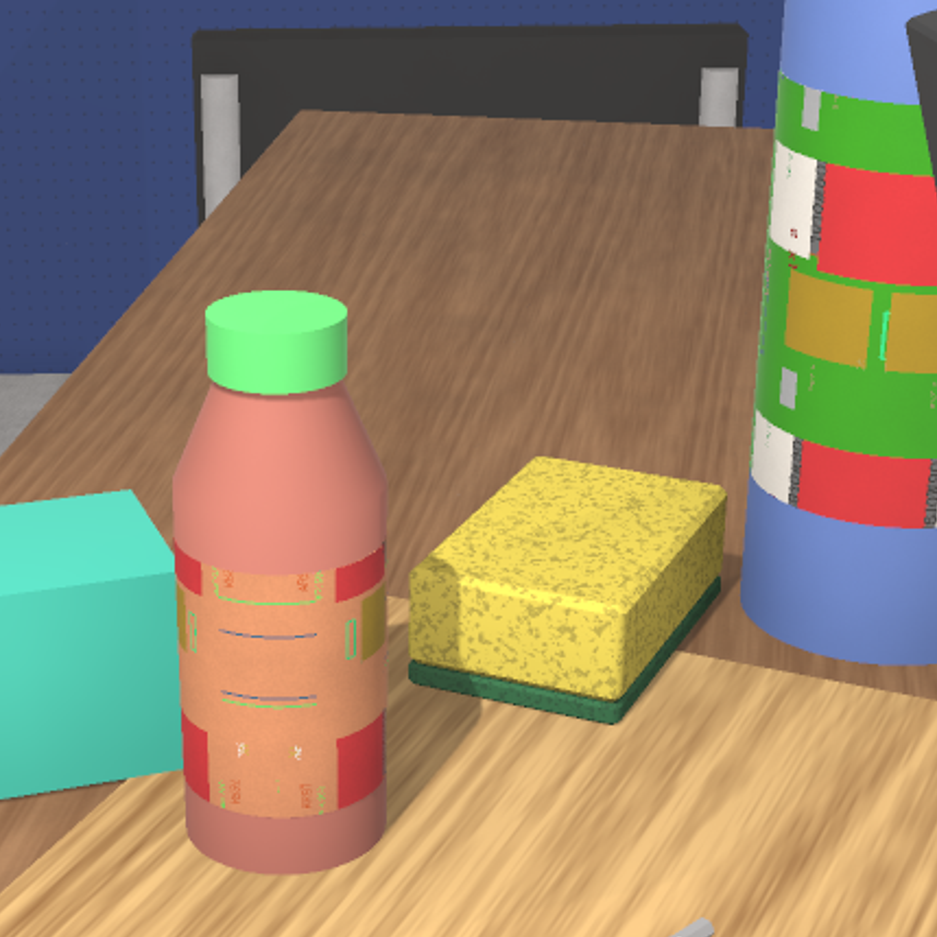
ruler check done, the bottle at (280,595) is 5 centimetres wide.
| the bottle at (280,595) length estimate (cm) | 14 |
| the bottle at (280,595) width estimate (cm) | 5 |
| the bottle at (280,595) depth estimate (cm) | 53 |
